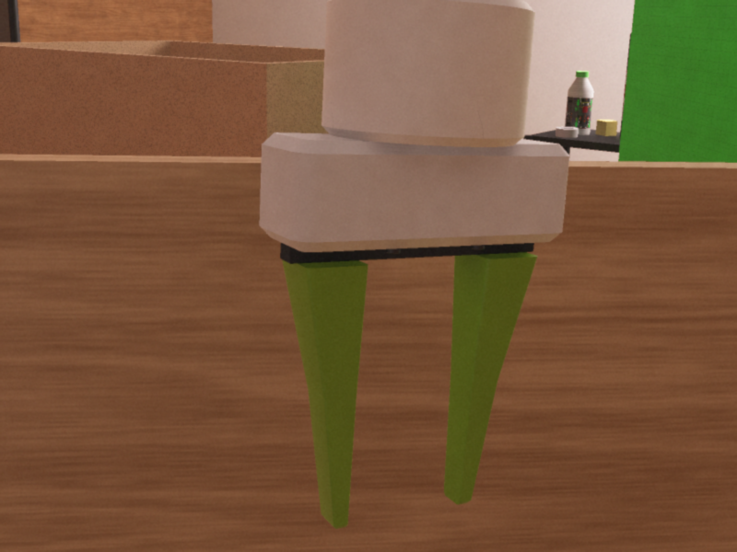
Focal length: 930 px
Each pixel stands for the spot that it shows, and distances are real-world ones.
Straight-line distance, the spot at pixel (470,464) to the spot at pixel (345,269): 10 cm.
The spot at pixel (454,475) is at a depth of 35.9 cm.
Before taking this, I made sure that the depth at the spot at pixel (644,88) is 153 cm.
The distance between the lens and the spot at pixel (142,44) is 115 cm.
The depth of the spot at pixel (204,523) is 53.7 cm.
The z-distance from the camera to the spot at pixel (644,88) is 153 cm.
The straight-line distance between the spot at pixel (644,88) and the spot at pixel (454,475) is 130.2 cm.
